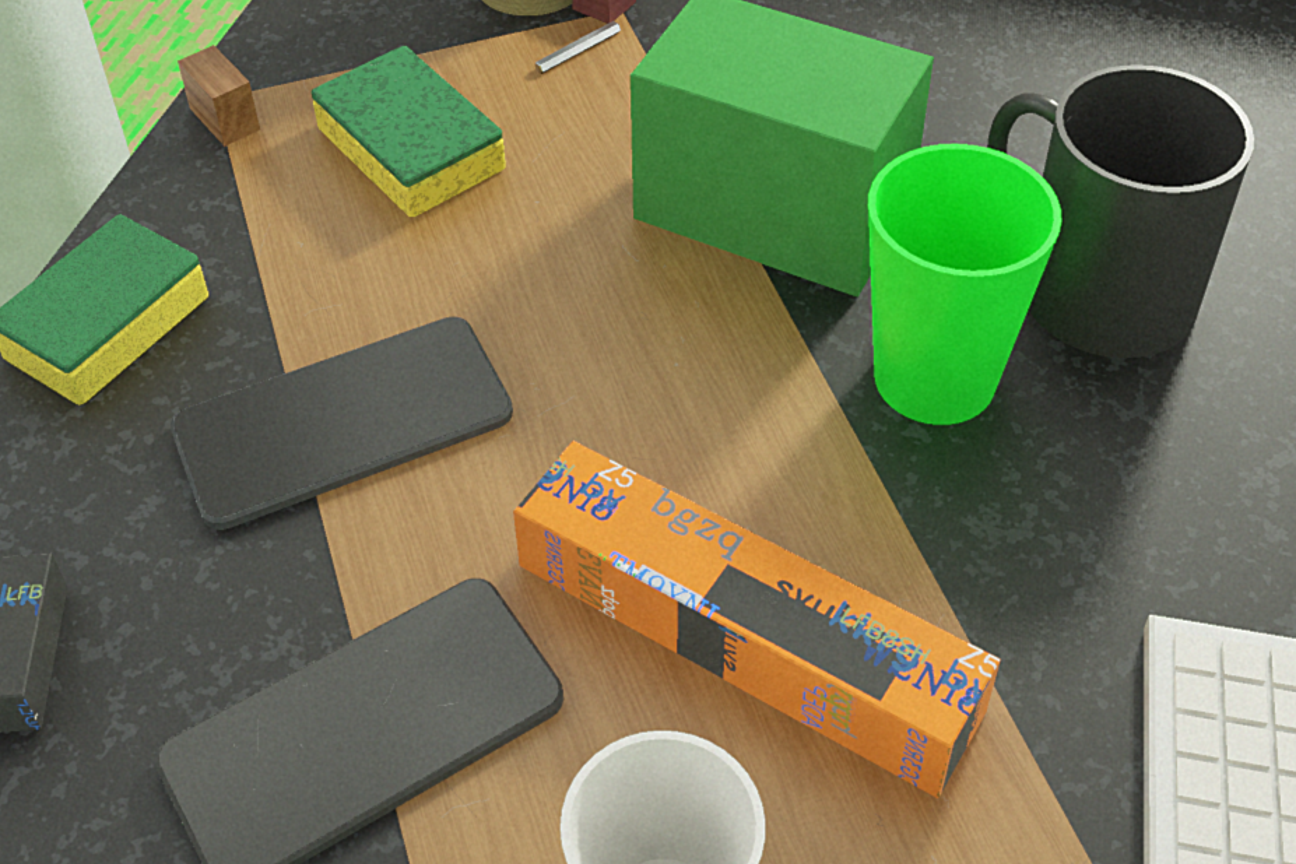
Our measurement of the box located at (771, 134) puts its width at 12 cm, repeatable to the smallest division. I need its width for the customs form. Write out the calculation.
Physical size = 12.0 cm (from the question)
Answer: 12.0 cm
